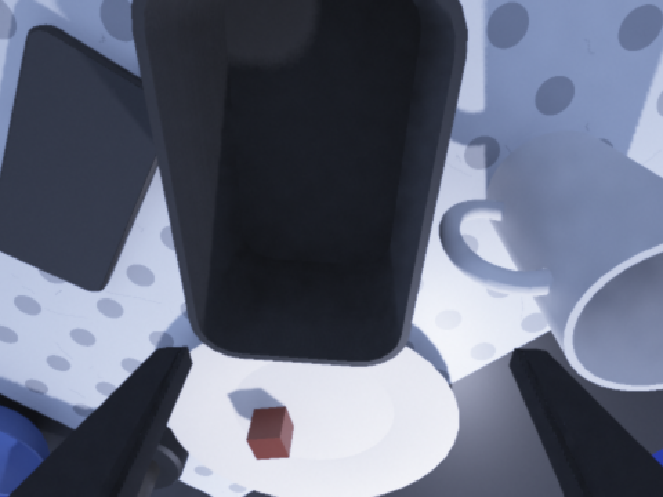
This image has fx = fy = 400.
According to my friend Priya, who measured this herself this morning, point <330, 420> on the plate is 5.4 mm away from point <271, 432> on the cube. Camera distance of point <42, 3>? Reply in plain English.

The depth is 19.3 centimeters.

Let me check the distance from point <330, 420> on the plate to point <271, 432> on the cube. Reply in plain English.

Roughly 5.4 centimeters. The 5.4 mm figure must have the wrong number or unit.

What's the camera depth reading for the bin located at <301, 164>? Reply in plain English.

Looks like 22.4 centimeters.

